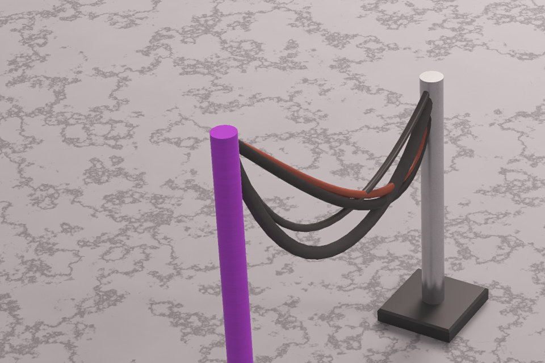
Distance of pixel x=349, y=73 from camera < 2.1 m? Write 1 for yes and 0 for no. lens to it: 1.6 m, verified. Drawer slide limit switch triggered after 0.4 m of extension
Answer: 1
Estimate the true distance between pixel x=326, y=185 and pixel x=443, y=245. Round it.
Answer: I get 0.2 m.
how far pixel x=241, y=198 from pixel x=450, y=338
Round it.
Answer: I get 0.3 m.
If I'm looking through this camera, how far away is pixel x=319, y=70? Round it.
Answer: The depth is 1.6 m.
